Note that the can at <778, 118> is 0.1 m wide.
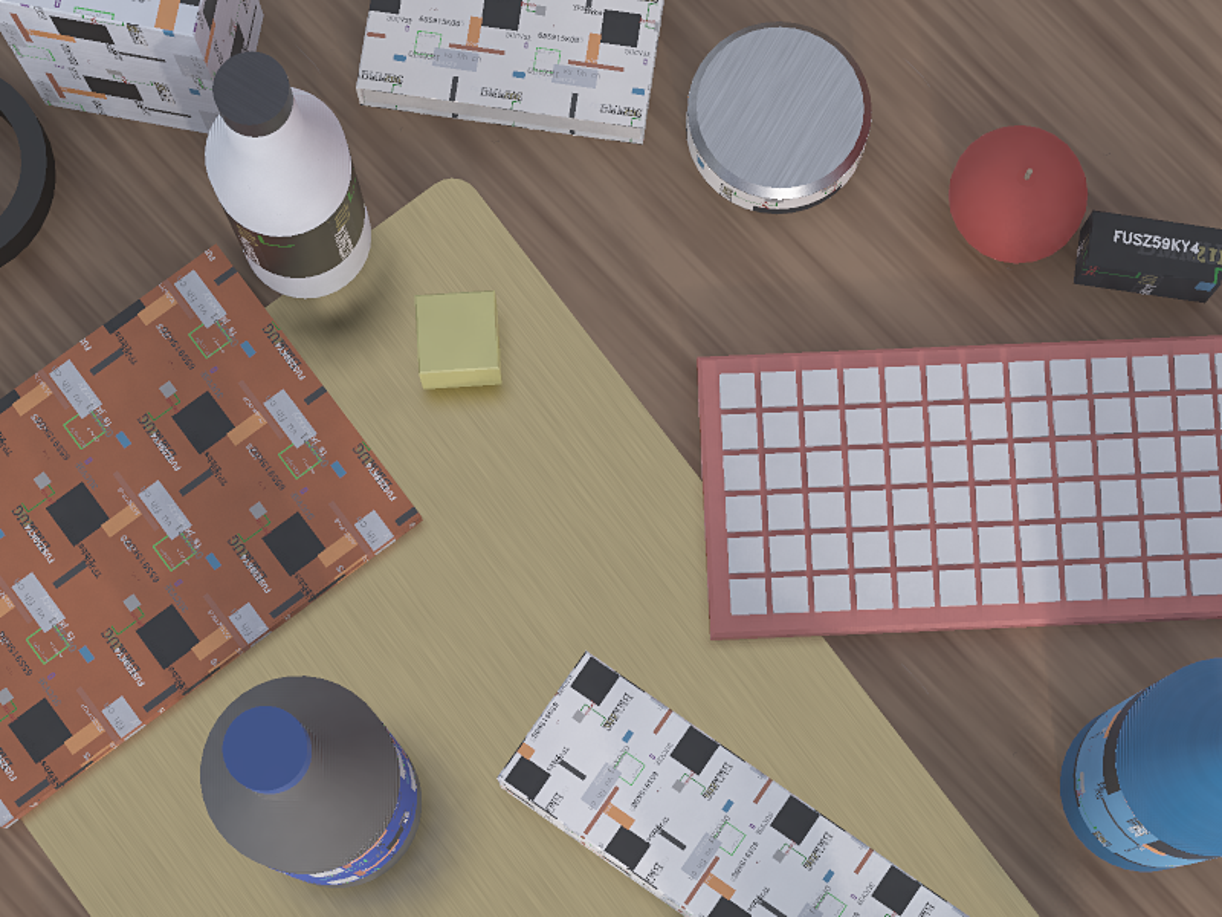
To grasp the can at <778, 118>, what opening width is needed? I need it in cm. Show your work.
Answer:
Physical size = 10.0 cm (from the question)
There's nothing to calculate: the width is 10.0 cm.
